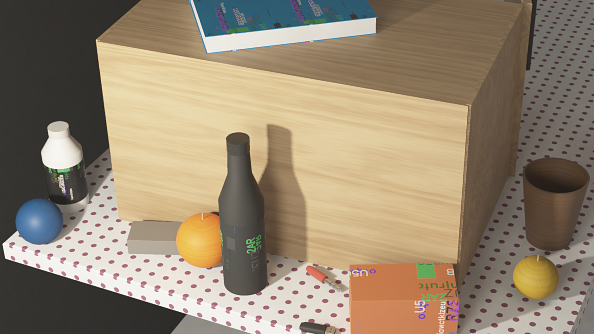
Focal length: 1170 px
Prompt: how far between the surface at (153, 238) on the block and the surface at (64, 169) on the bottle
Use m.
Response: around 0.17 metres

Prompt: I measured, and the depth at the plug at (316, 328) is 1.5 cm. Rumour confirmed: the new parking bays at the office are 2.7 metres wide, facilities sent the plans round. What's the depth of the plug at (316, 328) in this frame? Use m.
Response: 1.5 cm can't be right. It looks like about 1.51 metres.

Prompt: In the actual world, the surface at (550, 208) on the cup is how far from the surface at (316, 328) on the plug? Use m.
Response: around 0.36 metres

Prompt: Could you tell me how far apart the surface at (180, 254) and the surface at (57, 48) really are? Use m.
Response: around 0.61 metres

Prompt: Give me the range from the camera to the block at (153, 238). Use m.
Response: around 1.65 metres

